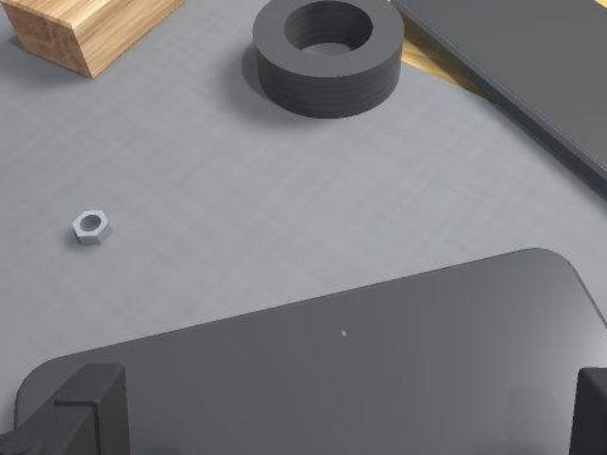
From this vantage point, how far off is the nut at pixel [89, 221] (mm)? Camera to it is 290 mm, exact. 290 mm
